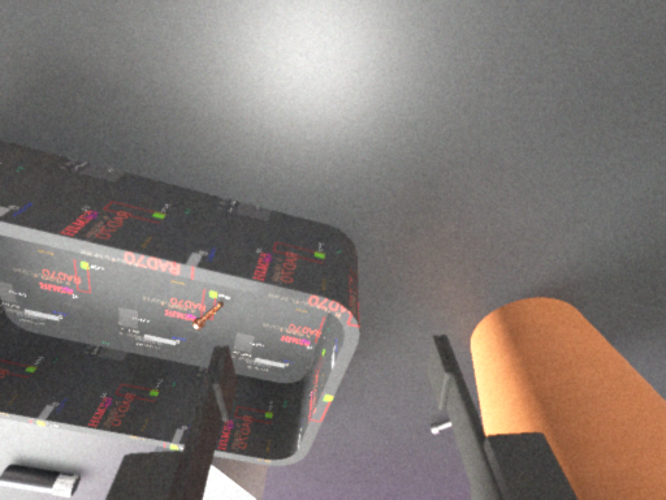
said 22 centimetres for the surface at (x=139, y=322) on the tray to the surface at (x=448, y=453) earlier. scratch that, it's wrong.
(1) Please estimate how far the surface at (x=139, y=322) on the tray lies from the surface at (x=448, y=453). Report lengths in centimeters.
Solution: 21.5 centimetres
